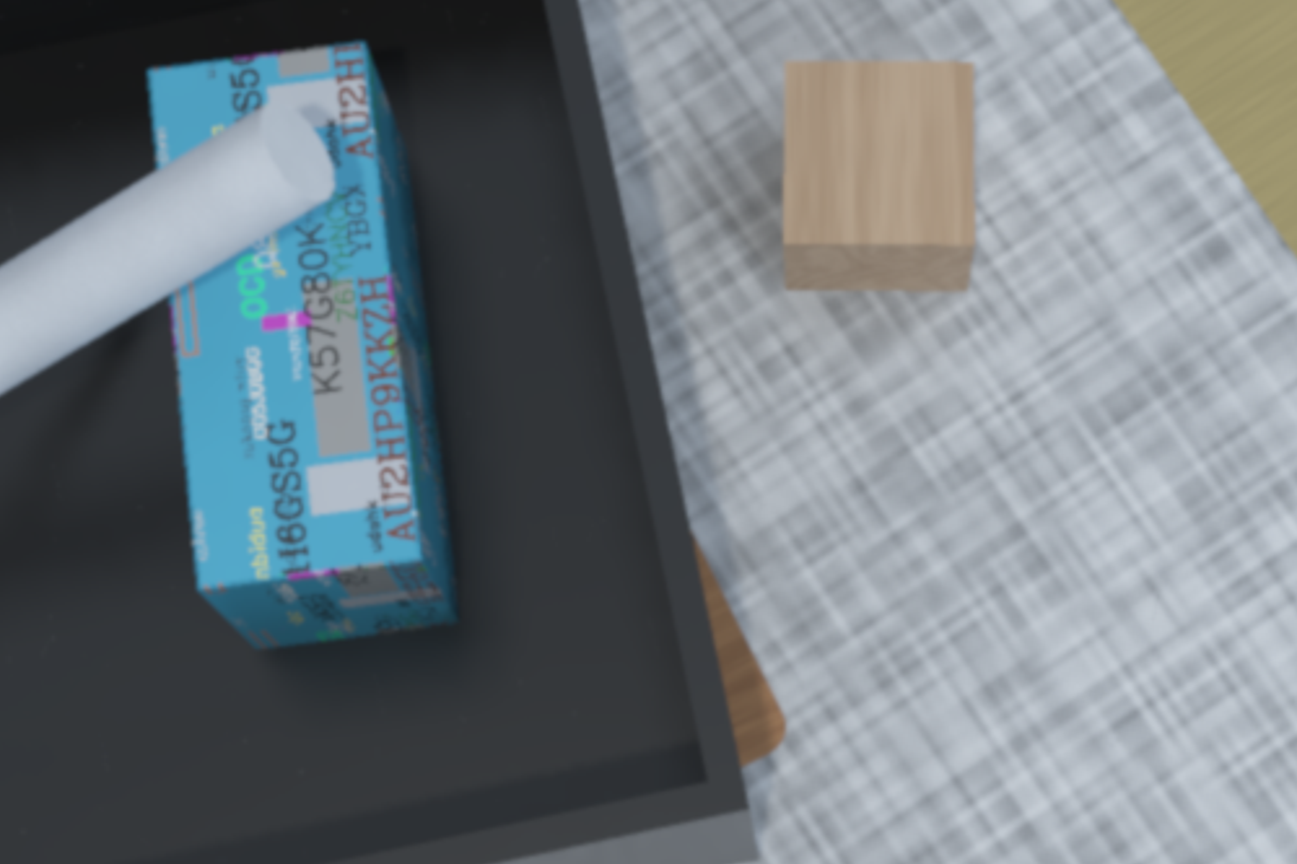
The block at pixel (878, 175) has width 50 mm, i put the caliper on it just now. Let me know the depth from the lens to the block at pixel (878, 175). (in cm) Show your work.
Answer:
Physical size ≈ 5.0 cm (as stated)
Edges: (784, 175), (974, 175)
Size in the image = 974 − 784 = 190 px
Focal length ≈ 3700 px
Distance = focal length × physical size ÷ size in the image = 3700 × 5.0 ÷ 190 = 97.4 cm
